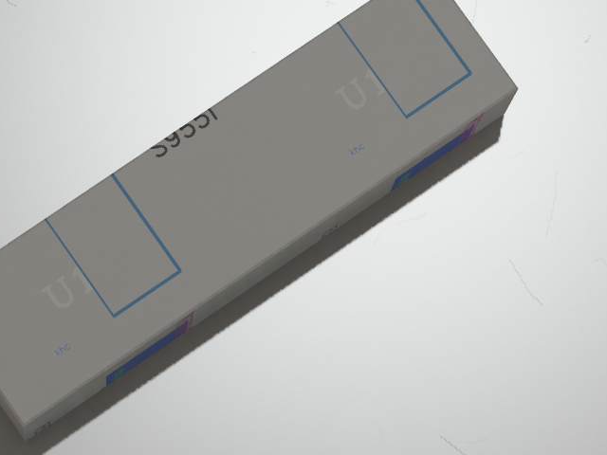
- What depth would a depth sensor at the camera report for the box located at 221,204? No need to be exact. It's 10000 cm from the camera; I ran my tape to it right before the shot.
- About 101 cm, going by the photo. Is 10000 cm a typo?
